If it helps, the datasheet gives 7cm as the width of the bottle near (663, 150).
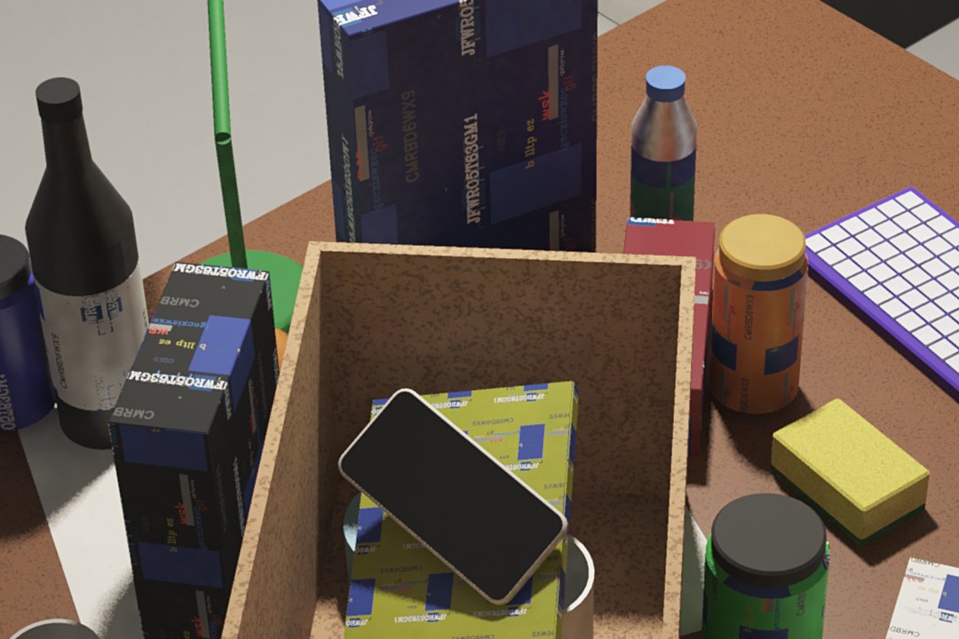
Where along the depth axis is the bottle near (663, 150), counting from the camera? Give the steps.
Actual size: about 7.0 cm (your figure)
Opposite edges: (632, 142), (696, 143)
Size in the image = sqrt((696 - 632)^2 + (143 - 142)^2) = 64 px
Focal length: about 2600 px
Distance from the camera = focal length * actual size / size in the image = 2600 * 7.0 / 64 = 284.4 cm
